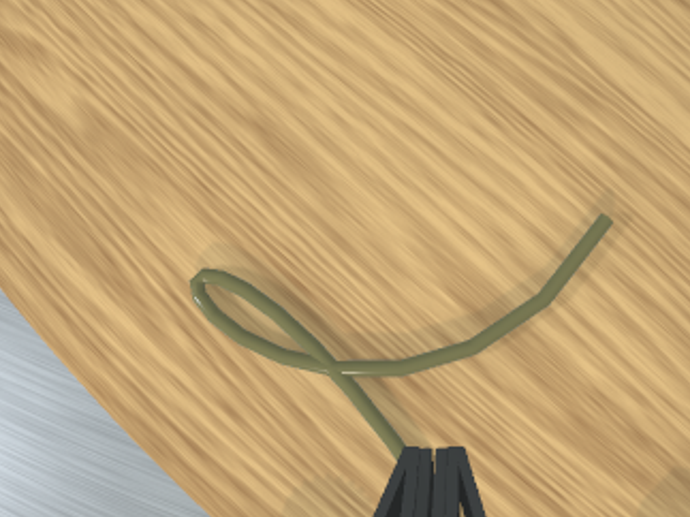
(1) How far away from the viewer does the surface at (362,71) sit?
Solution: 20.9 centimetres.
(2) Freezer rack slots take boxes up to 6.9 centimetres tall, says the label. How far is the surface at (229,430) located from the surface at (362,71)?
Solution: 11.2 centimetres.
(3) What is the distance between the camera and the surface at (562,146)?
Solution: 19.8 centimetres.
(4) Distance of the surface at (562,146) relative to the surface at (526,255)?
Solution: 3.5 centimetres.
